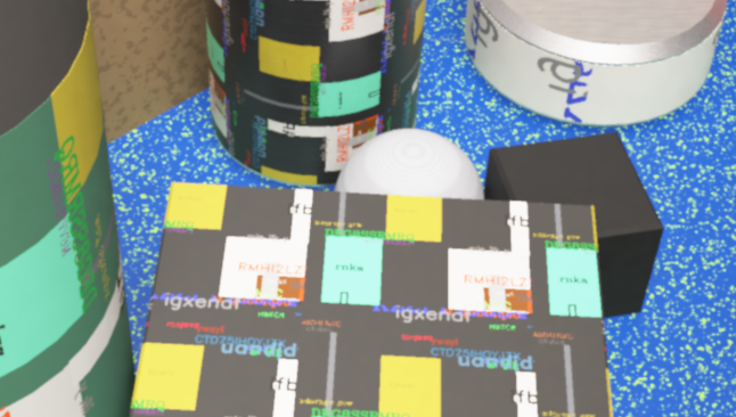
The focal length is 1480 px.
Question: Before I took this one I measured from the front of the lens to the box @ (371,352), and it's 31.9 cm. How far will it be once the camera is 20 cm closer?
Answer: 11.9 cm.

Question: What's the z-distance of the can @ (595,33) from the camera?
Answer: 43.5 cm.

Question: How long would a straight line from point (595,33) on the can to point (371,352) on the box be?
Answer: 15.7 cm.

